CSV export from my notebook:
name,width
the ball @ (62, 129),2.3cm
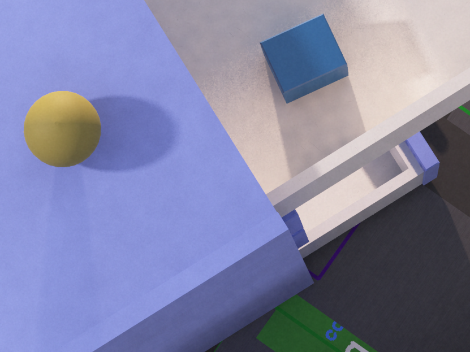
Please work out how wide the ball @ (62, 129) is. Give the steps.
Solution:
True span ≈ 2.3 cm (from the question)
Answer: 2.3 cm
